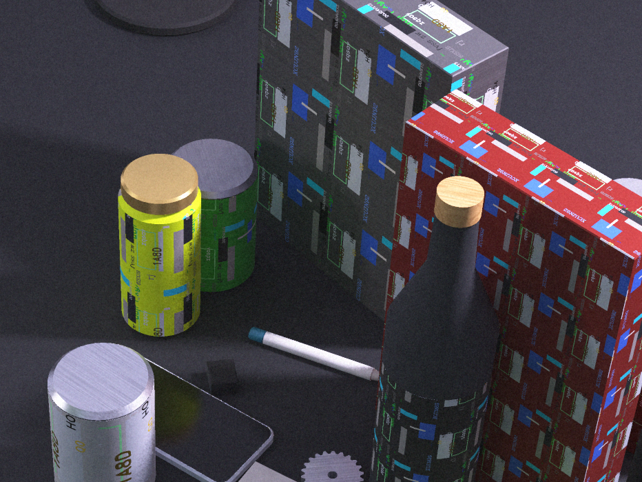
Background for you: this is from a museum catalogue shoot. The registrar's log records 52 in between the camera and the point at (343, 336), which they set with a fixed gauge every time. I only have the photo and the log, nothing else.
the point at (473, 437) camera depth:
44.5 in
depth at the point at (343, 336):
52 in
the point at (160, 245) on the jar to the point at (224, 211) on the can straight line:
2.7 in
